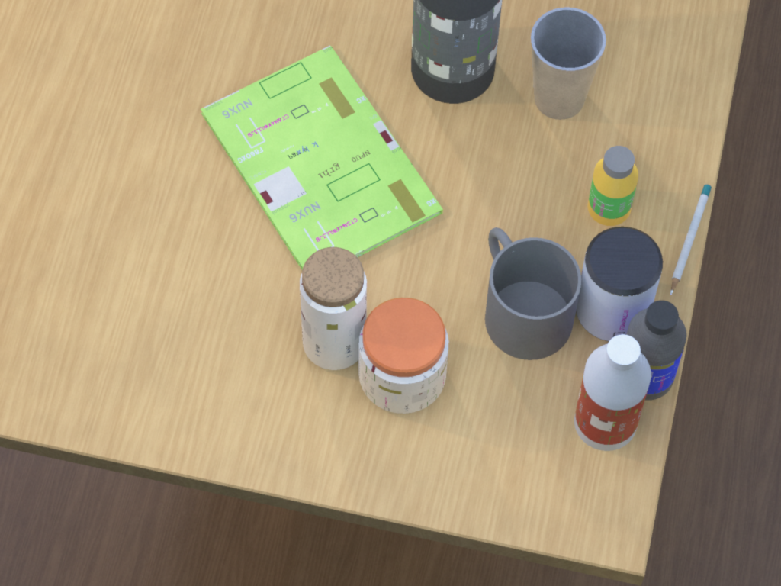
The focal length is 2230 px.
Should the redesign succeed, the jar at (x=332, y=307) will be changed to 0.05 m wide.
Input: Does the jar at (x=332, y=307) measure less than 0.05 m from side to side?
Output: no
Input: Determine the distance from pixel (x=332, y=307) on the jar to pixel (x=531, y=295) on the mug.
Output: ~0.25 m
